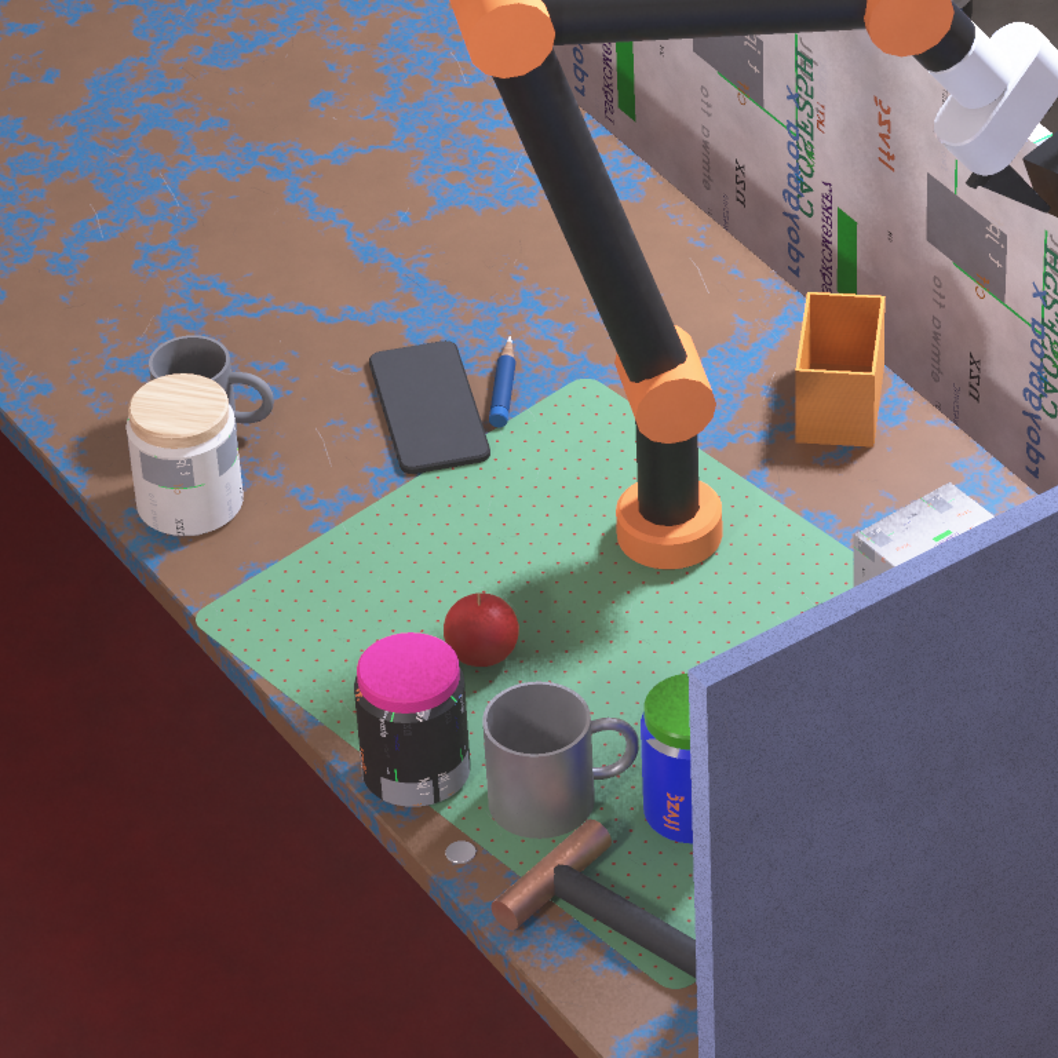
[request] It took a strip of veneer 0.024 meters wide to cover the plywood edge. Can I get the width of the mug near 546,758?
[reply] Approx. 0.1 meters.
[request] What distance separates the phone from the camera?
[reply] Approx. 3.85 meters.
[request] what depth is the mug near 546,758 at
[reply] Approx. 3.42 meters.
